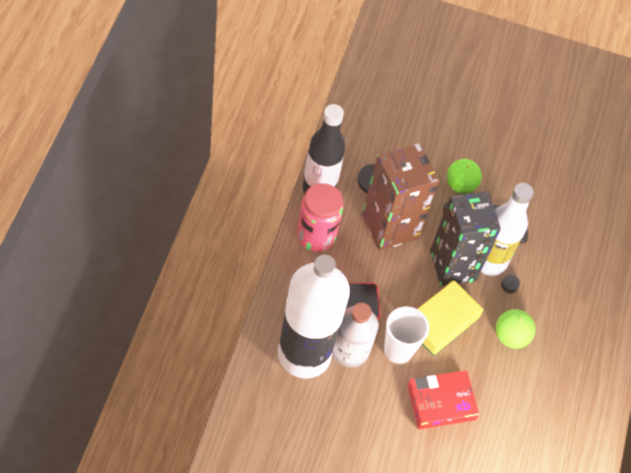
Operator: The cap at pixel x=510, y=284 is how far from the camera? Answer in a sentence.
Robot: That's 6.7 ft.
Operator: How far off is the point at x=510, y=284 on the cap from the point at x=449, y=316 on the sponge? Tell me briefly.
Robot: About 0.5 ft apart.
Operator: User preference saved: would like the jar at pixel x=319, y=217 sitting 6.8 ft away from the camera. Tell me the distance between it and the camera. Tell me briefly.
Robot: Roughly 6.4 ft from the viewpoint.
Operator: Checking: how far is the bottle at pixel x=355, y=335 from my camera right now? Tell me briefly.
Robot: Roughly 6.2 ft.
